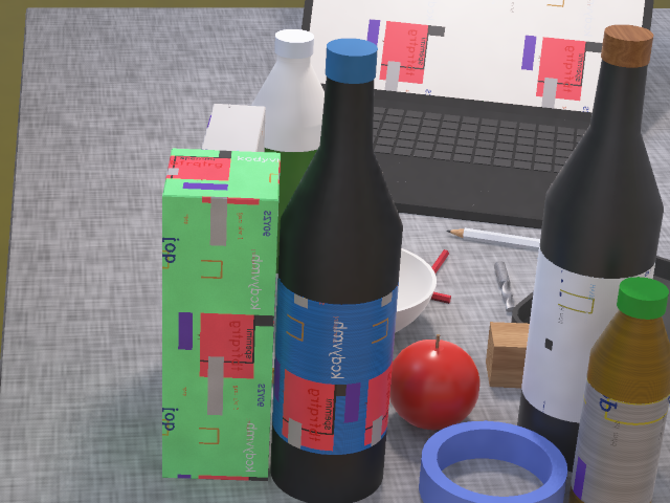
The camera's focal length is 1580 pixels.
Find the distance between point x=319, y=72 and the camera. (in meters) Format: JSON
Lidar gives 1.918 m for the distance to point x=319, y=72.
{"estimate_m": 1.918}
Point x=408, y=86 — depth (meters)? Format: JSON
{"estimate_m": 1.905}
